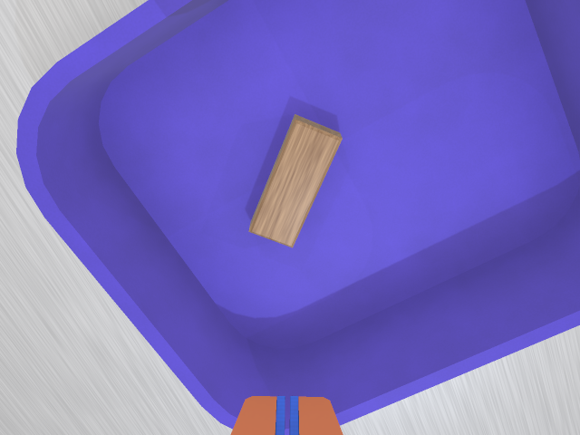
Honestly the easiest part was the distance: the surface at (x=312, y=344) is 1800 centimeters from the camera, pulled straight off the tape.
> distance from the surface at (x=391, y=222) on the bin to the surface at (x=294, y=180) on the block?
6.3 centimeters
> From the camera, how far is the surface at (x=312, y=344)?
1800 centimeters can't be right. It looks like about 29.1 centimeters.
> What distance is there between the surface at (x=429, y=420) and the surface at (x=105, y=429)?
22.2 centimeters
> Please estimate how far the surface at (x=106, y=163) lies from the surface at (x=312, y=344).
15.9 centimeters
